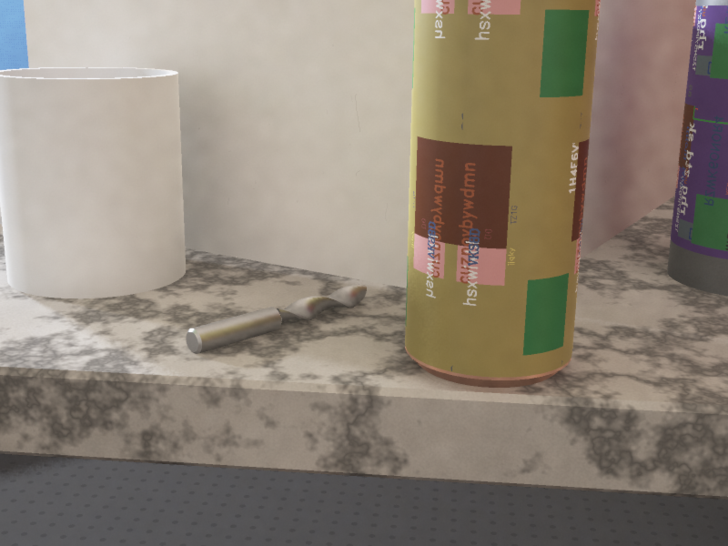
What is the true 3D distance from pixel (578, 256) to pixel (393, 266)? 0.112 meters
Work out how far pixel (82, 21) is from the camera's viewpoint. 0.435 meters
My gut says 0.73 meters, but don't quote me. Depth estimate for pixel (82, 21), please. 0.435 meters
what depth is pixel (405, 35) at 0.352 meters
